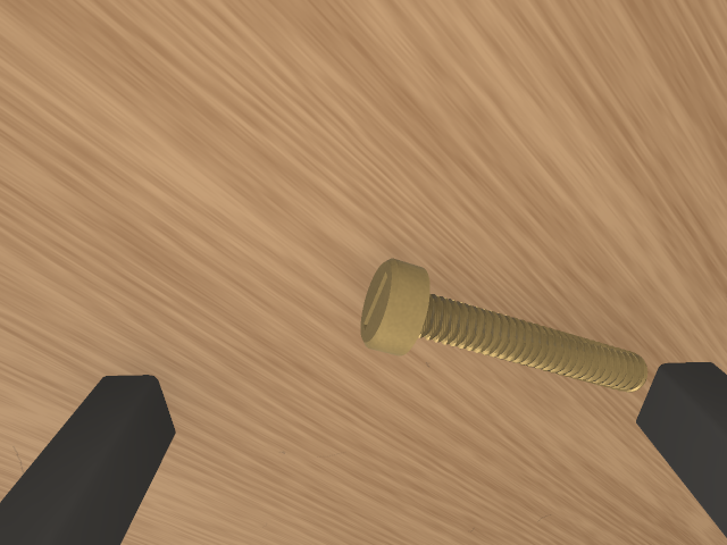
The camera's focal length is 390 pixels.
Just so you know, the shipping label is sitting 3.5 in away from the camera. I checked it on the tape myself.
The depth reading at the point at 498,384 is 4.2 in.
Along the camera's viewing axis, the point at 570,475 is 4.9 in out.
